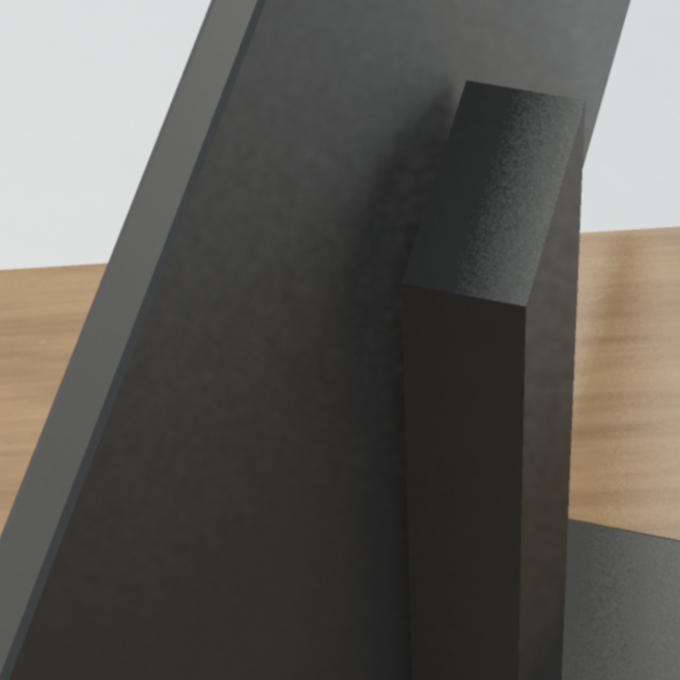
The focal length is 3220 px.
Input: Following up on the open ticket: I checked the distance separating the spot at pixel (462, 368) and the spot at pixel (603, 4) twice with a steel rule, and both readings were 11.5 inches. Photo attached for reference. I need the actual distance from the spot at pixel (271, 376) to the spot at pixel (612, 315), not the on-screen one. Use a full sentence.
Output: Between the spot at pixel (271, 376) and the spot at pixel (612, 315), the distance is 20.6 inches.
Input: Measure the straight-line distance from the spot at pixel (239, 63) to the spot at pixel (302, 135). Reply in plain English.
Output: Straight-line distance, the spot at pixel (239, 63) to the spot at pixel (302, 135): 2.4 inches.
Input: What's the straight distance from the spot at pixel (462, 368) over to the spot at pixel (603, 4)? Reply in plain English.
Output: Straight-line distance, the spot at pixel (462, 368) to the spot at pixel (603, 4): 11.5 inches.
